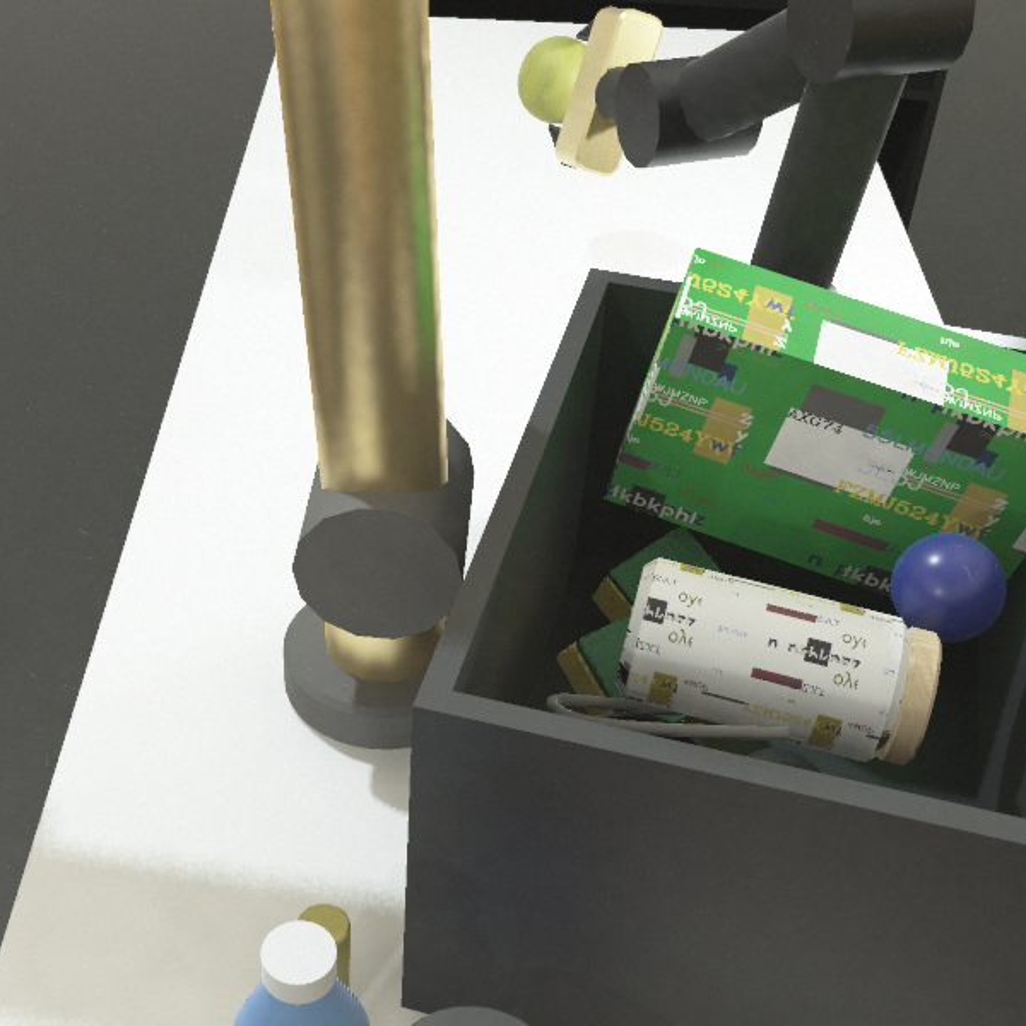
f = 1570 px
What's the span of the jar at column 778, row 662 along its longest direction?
Approximately 149 millimetres.
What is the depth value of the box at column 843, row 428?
Approximately 872 millimetres.
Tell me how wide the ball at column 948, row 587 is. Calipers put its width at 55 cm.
I think there's been a mix-up: it looks like 55 millimetres, not 55 cm.
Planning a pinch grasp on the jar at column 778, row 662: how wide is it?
Approximately 68 millimetres.
